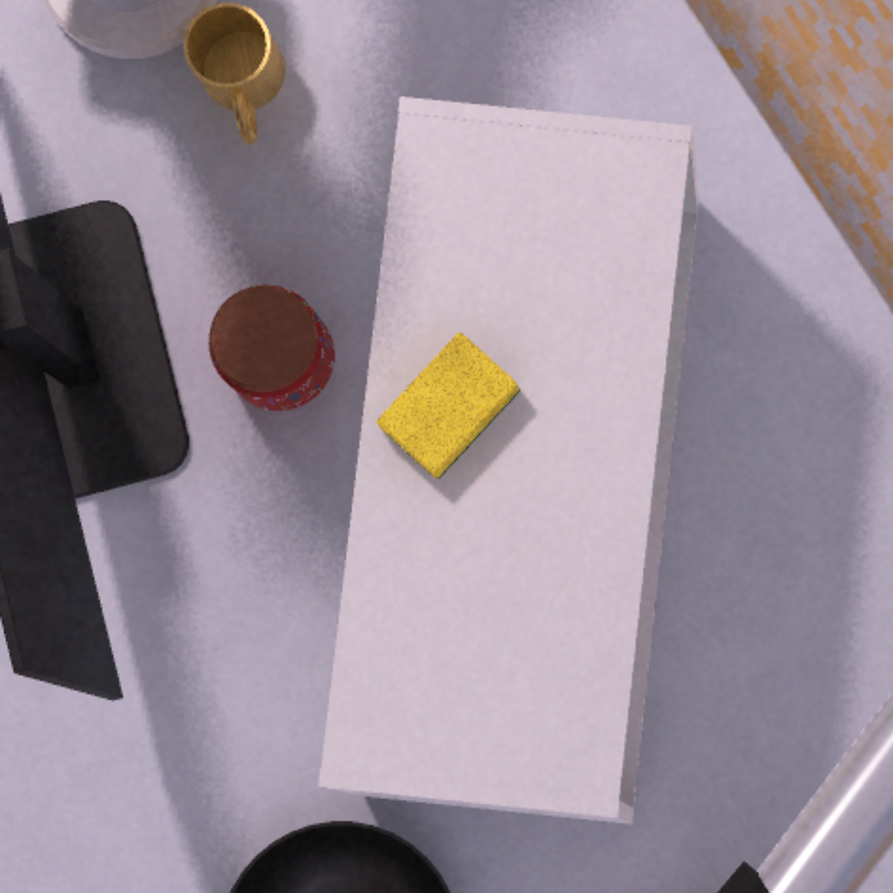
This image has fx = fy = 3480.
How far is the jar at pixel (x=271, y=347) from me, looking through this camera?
About 258 centimetres

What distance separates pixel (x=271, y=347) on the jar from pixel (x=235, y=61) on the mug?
About 26 centimetres

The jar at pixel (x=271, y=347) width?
About 10 centimetres

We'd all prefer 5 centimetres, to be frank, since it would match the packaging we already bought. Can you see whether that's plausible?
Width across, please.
About 10 centimetres

